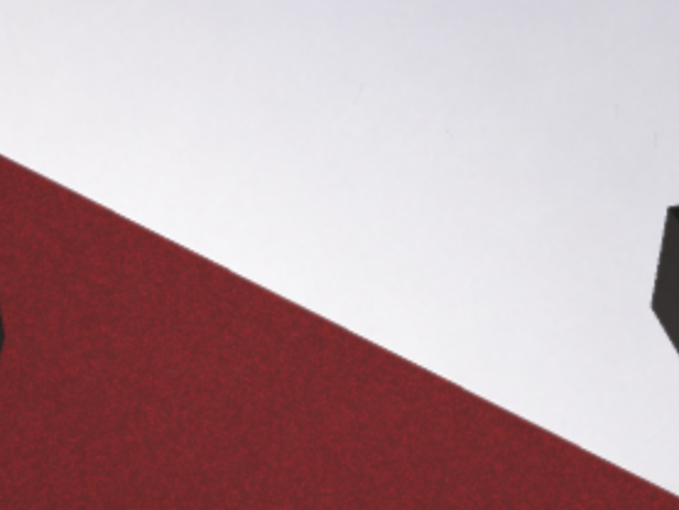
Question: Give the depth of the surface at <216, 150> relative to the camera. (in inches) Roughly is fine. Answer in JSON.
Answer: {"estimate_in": 20}

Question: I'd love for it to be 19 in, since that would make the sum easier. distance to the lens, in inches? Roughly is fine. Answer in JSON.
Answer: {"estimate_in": 20}

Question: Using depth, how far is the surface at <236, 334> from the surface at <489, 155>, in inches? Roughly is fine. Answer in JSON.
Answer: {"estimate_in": 41}

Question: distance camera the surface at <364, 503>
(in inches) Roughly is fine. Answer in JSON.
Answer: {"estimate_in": 62}

